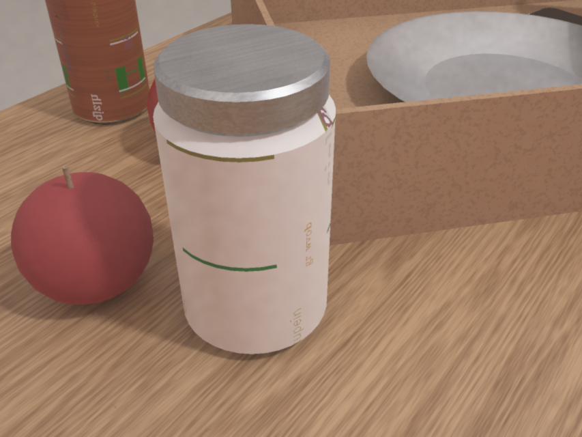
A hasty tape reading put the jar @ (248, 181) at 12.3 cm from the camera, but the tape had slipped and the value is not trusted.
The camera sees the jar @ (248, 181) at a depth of 19.7 cm.
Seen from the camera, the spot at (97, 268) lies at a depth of 25 cm.
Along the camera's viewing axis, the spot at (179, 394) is 24.2 cm out.
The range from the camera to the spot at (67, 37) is 37 cm.
